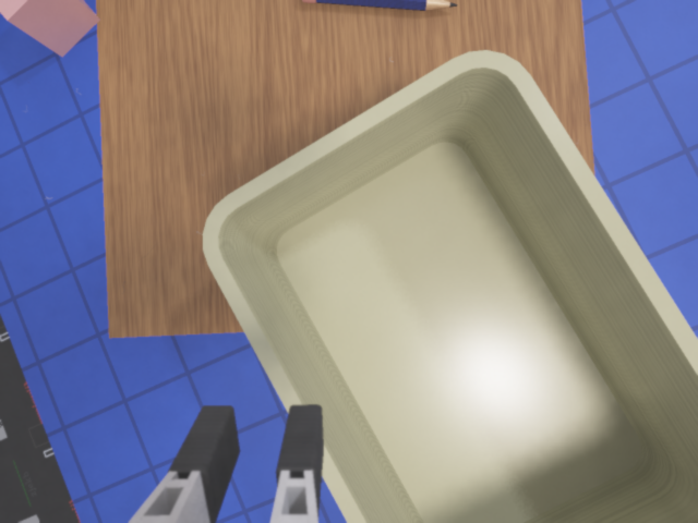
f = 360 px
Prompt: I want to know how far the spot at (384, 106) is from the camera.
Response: 5.7 inches.

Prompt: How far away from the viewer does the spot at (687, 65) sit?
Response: 8.4 inches.

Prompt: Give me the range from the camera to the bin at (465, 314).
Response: 8.6 inches.

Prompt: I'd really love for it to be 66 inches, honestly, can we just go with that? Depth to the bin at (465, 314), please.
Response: 8.6 inches.

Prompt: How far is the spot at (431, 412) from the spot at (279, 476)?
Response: 6.4 inches.

